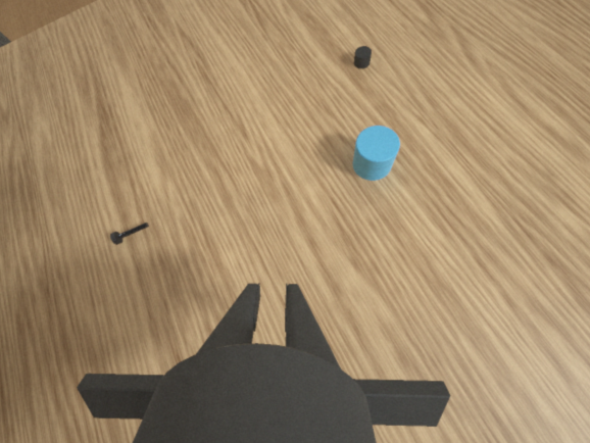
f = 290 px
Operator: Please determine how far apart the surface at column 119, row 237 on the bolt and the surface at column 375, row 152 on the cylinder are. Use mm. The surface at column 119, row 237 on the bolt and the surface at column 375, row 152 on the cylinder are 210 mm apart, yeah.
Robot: 210 mm
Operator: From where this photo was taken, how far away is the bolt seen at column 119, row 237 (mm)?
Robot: 231 mm
